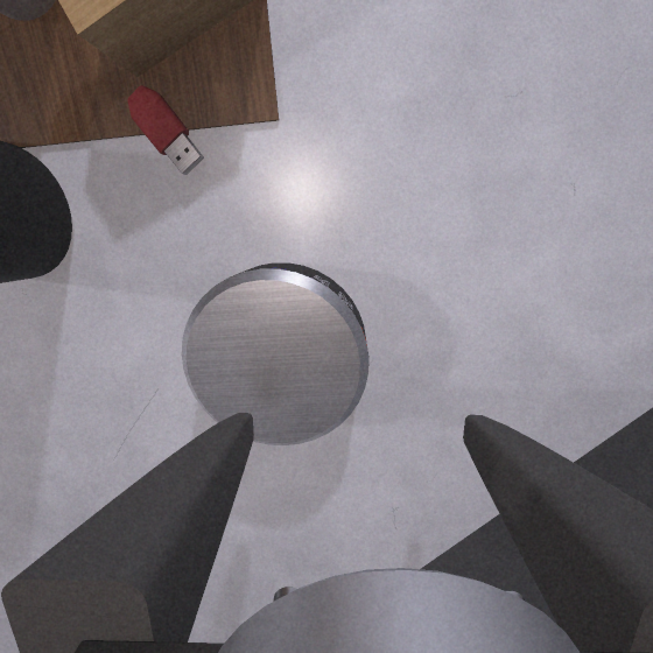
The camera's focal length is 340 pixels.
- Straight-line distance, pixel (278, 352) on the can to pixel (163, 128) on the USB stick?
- 0.11 m
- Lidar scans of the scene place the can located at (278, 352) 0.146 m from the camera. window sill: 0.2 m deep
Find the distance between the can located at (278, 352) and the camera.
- 0.146 m
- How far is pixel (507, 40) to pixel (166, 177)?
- 0.16 m
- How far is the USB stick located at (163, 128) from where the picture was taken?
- 0.147 m
